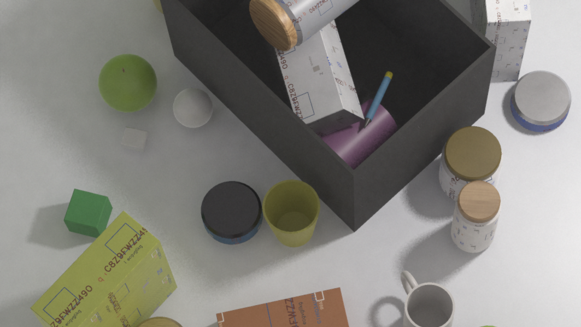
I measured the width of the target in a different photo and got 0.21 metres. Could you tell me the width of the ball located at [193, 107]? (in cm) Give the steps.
Distance from the camera ~ 220.9 cm
Opposite edges: (179, 93), (206, 121)
Size in the image = sqrt((206 - 179)**2 + (121 - 93)**2) = 39 px
Focal length ~ 1560 px
Actual size = distance from the camera * size in the image / focal length = 220.9 * 39 / 1560 = 5.5 cm
